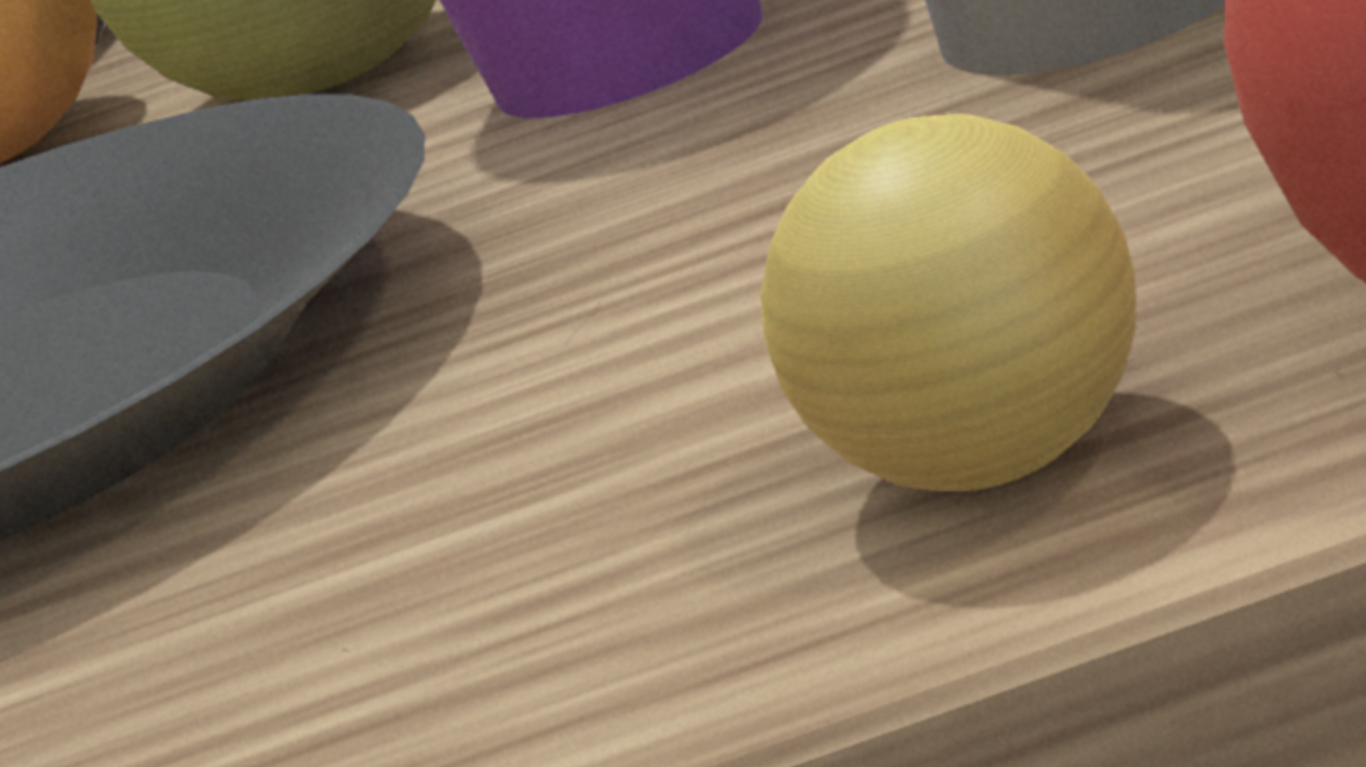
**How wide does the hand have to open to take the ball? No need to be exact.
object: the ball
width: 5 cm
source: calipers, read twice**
5 cm.

